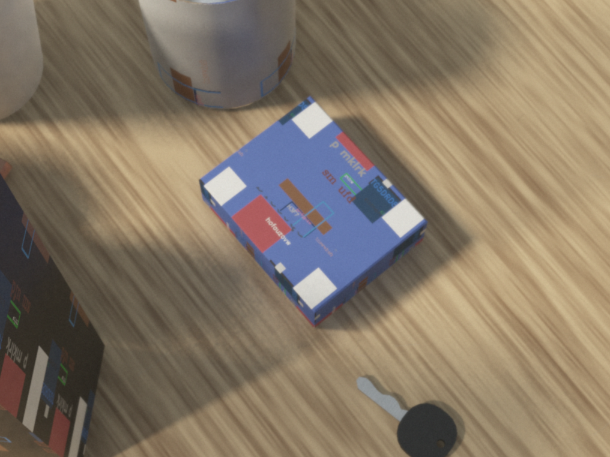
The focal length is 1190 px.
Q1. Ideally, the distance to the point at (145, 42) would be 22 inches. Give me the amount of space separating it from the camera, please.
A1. That's 24.3 inches.

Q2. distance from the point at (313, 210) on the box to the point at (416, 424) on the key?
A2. Estimated: 4.3 inches.

